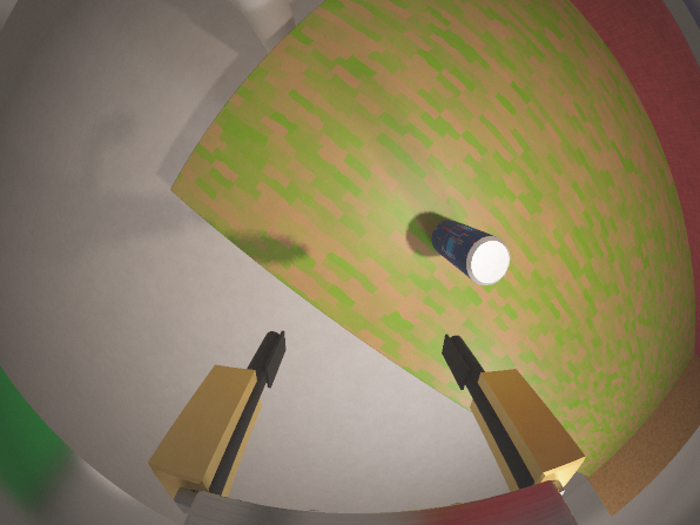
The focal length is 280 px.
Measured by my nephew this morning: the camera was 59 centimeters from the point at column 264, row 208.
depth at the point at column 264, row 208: 59 centimeters
